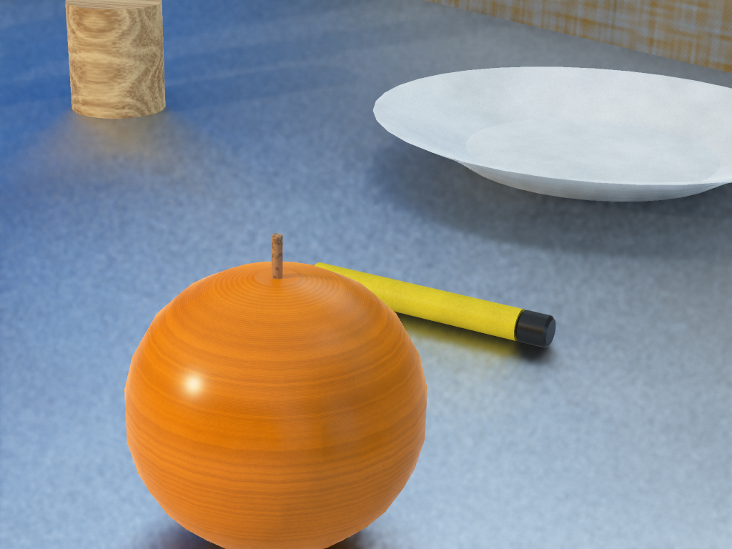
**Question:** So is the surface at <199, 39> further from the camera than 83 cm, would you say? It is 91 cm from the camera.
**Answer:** Yes

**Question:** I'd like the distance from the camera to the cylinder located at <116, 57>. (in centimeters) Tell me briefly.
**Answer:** Relative to the camera, the cylinder located at <116, 57> sits at a depth of 69 cm.

